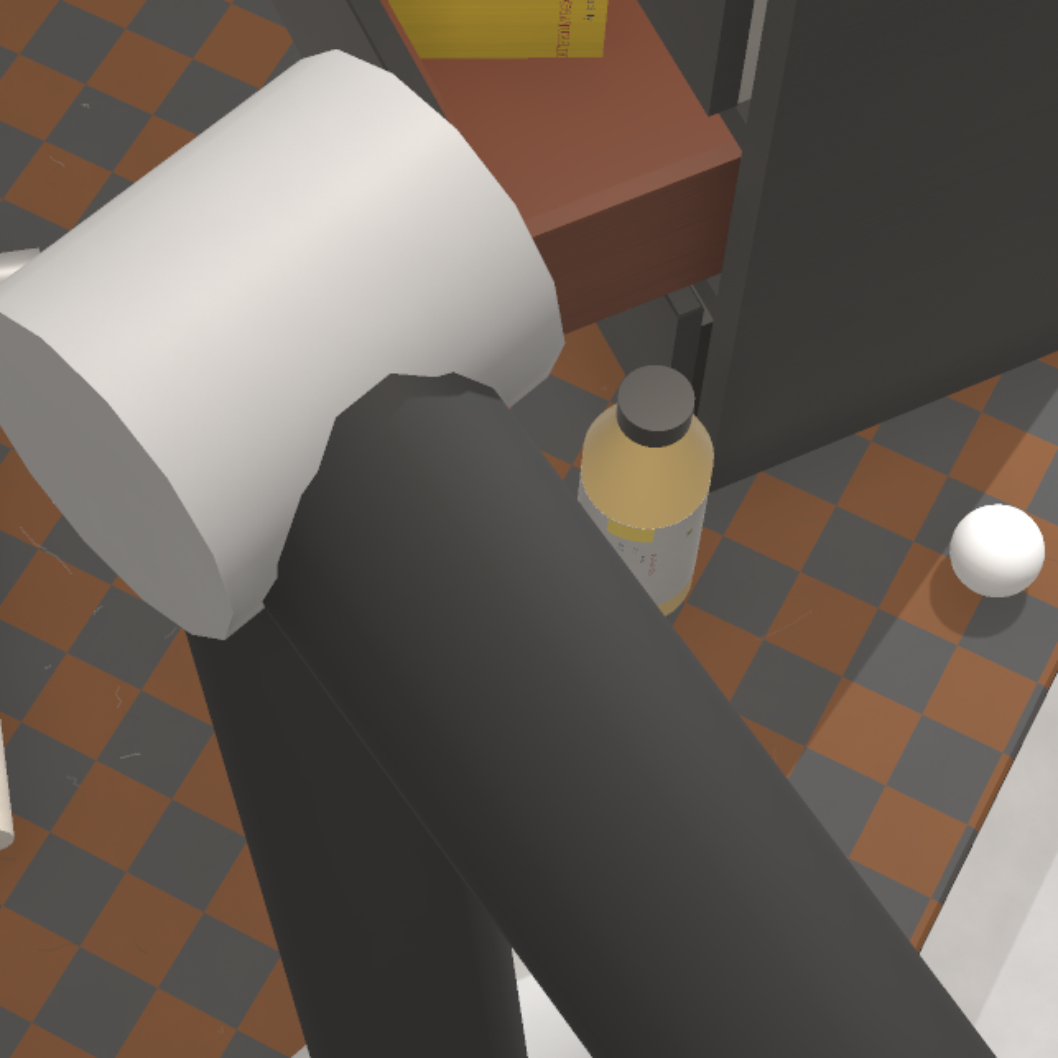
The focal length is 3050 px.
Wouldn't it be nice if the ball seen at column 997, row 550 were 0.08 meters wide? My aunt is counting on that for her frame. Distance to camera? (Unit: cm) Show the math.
Real size ~ 3.9 cm
Endpoints: (950, 551), (1044, 551)
Size in pixels = 1044 - 950 = 94 px
Distance from the camera = focal length * real size / size in pixels = 3050 * 3.9 / 94 = 126.5 cm
